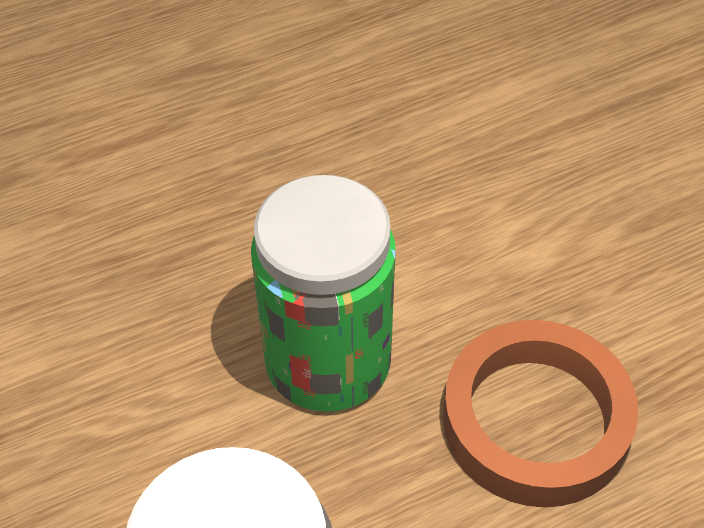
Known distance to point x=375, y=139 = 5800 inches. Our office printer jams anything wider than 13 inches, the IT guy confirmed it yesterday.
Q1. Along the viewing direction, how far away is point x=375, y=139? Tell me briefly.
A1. It looks closer to 29.6 inches, so I'd double-check that 5800 inches.

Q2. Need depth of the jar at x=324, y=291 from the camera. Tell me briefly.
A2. I'd say 21 inches.

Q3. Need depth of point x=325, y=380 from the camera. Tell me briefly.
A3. 23.3 inches, roughly.

